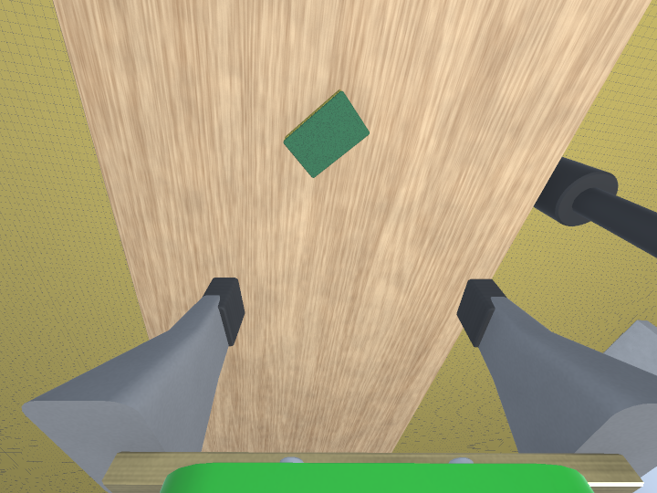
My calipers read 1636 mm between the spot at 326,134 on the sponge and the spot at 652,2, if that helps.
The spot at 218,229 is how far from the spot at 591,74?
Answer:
544 mm
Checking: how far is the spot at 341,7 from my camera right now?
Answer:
The depth is 302 mm.
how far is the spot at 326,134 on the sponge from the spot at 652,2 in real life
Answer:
1636 mm, going by the figure you gave.
